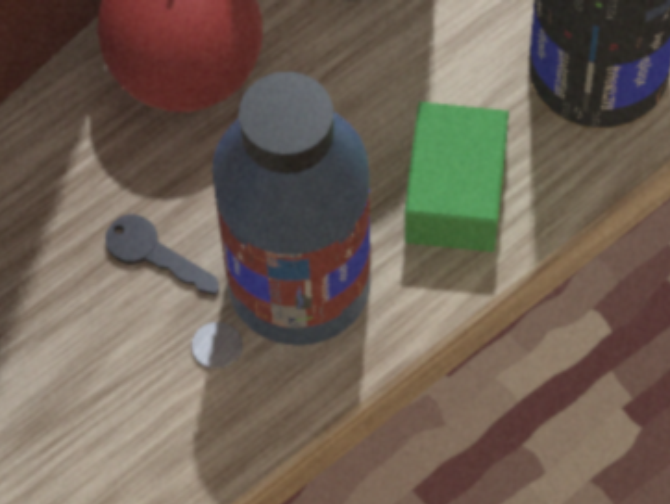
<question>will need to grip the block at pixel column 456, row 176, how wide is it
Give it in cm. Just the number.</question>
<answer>3.2</answer>
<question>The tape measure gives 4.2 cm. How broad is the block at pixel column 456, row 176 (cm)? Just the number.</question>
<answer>4.2</answer>
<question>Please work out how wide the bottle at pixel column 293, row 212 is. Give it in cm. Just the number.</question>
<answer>6.5</answer>
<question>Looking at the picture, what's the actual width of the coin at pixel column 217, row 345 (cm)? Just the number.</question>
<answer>2.3</answer>
